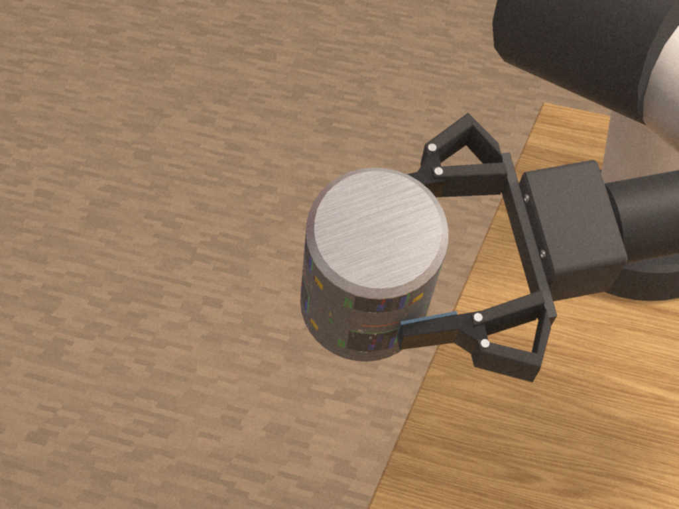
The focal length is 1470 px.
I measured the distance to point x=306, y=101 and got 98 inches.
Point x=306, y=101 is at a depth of 98 inches.
